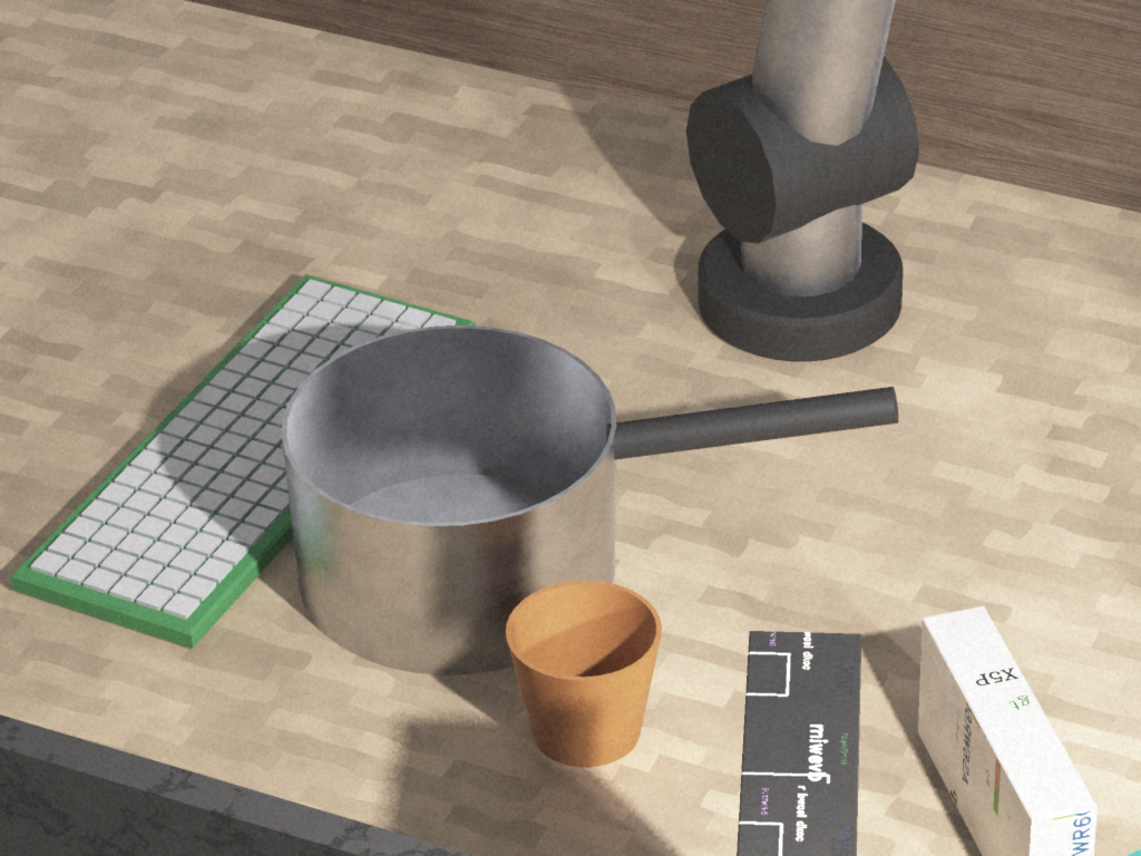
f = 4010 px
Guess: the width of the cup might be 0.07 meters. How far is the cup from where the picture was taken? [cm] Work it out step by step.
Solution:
Actual size ≈ 8.1 cm
Opposite edges: (512, 657), (649, 687)
Size in the image = √((649 − 512)² + (687 − 657)²) = 140 px
Depth = focal length × actual size ÷ size in the image = 4010 × 8.1 ÷ 140 = 232.0 cm
